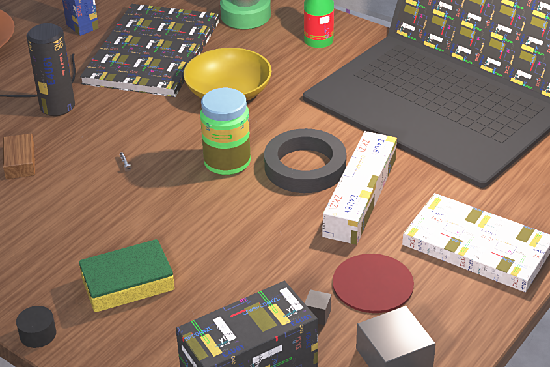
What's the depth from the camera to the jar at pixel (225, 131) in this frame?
Somewhere near 145 cm.
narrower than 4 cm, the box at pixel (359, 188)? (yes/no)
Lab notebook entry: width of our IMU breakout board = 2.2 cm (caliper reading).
No.
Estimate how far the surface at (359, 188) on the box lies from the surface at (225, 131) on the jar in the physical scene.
It's about 19 cm.
